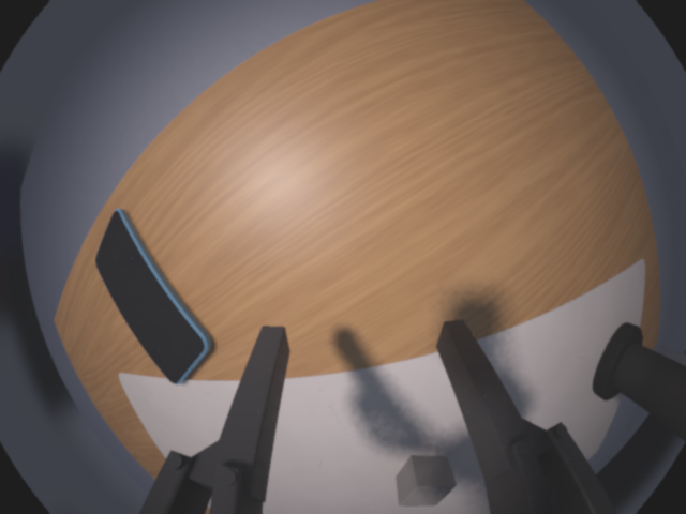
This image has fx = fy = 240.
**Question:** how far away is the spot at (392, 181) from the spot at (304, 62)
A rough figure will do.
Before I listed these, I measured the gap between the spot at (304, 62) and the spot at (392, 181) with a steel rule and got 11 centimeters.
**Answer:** 11 centimeters

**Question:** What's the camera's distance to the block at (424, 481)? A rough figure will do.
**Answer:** 12 centimeters

